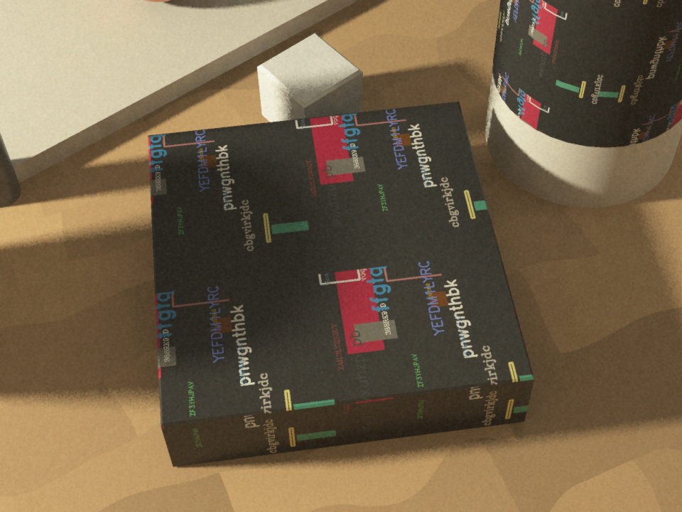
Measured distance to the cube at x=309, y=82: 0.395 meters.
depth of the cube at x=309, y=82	0.395 meters.
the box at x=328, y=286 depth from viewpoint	0.344 meters.
